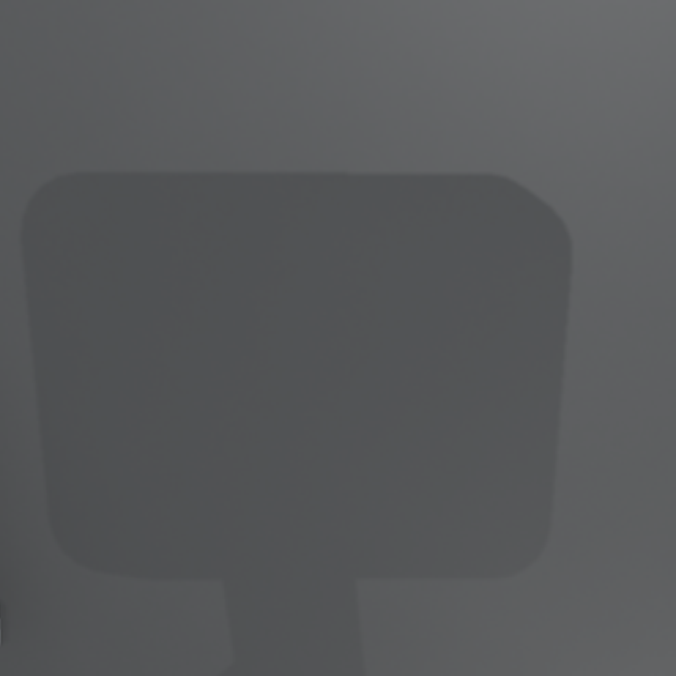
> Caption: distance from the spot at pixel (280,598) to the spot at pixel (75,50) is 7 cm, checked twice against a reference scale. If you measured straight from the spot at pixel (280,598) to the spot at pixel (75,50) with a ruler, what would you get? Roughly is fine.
7 cm
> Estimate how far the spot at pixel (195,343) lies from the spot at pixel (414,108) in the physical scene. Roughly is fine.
approx. 4 cm
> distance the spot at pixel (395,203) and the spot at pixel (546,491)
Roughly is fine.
approx. 4 cm
